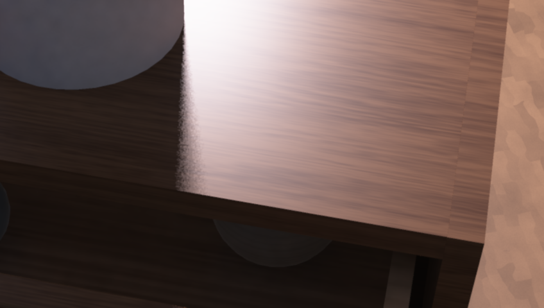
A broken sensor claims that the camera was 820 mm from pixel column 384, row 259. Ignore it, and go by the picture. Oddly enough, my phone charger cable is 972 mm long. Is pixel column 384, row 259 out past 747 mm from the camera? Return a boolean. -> False
